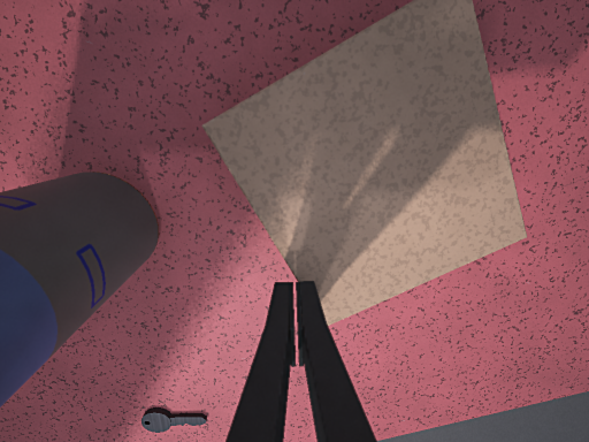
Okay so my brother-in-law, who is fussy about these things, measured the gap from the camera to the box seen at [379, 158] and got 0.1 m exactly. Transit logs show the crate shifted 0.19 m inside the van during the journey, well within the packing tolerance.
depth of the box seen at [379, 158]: 0.1 m.
